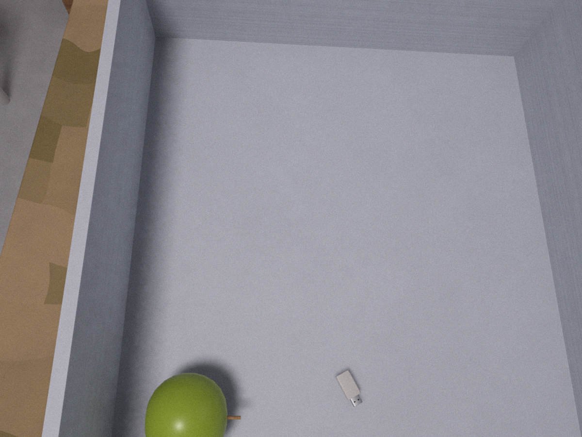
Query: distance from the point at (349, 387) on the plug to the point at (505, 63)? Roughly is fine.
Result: 38 cm
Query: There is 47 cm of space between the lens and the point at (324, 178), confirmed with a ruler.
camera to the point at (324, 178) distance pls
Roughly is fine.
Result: 47 cm
